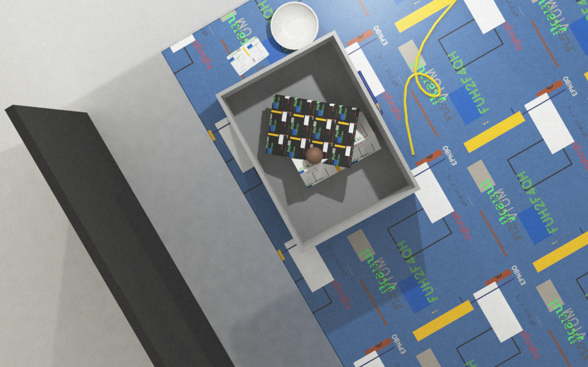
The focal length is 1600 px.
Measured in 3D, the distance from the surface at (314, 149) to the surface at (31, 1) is 1.13 m.
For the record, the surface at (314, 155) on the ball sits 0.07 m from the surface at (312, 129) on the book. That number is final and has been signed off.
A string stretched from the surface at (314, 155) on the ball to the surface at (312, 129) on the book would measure 0.07 m.
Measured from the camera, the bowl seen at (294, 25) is 3.76 m away.
